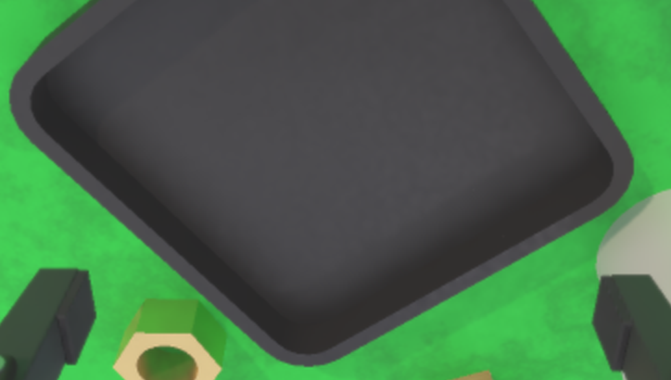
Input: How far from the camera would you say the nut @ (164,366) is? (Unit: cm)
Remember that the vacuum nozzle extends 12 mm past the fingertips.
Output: 28.7
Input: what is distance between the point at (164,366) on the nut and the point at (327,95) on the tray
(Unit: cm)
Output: 12.2
